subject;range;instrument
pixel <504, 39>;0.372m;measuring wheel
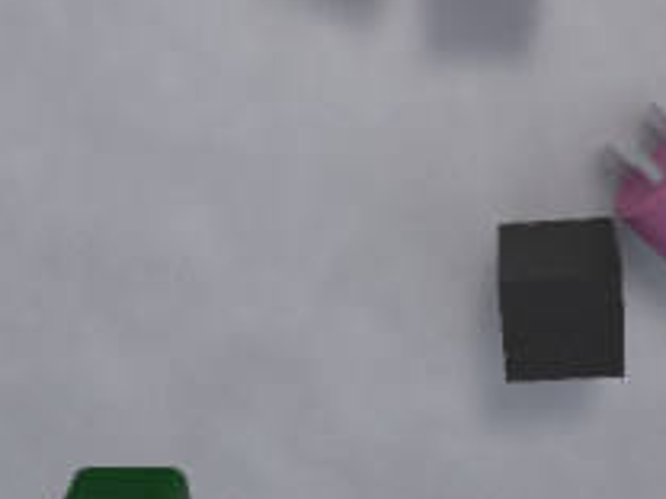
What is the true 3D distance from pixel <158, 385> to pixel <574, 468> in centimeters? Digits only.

18.3

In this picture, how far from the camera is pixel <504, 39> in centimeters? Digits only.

37.2

